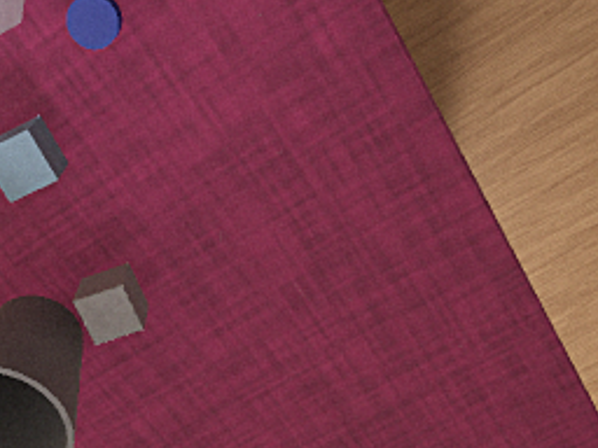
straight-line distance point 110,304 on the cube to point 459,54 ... 34 inches
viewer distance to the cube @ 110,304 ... 15 inches
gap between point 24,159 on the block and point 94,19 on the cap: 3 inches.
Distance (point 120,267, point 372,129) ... 6 inches
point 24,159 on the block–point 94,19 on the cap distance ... 3 inches
